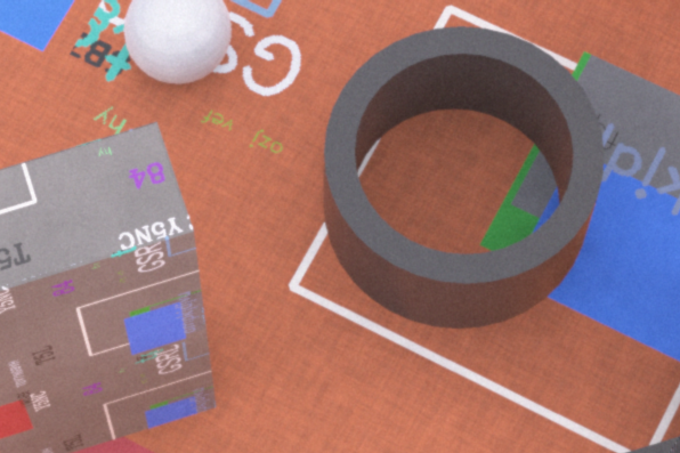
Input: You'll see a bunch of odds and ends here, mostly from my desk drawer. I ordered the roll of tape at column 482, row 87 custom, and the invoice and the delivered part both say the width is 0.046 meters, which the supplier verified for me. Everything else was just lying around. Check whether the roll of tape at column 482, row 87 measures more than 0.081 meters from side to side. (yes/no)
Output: no
